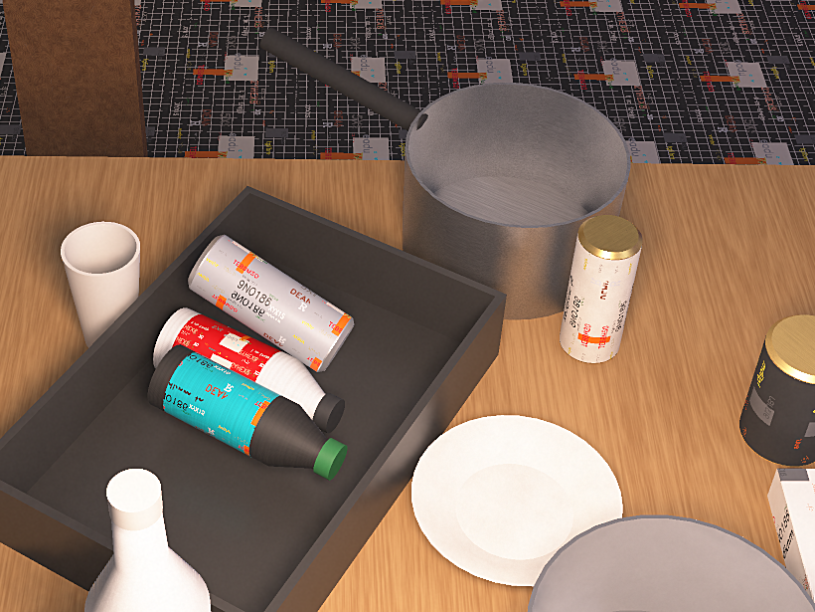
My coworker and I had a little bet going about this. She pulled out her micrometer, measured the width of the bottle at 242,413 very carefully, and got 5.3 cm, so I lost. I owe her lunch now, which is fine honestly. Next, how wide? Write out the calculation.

Physical size = 5.3 cm (your figure)
Answer: 5.3 cm
